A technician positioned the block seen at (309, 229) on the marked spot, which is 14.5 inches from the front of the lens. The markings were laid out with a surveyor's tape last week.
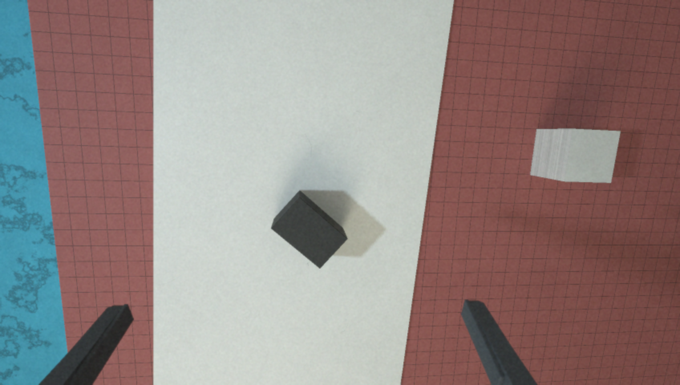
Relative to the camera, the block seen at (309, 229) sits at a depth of 14.5 inches.
